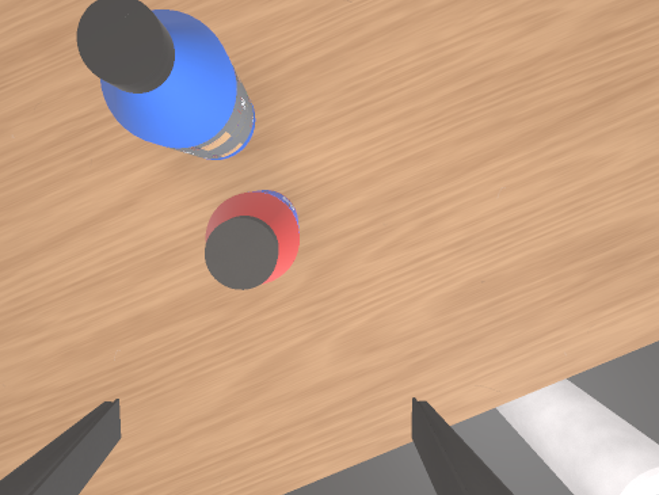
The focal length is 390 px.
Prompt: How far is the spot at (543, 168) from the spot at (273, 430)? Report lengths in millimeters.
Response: around 305 mm

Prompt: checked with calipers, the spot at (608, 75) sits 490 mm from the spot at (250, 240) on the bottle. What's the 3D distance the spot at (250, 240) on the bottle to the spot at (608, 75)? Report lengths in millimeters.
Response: 490 mm

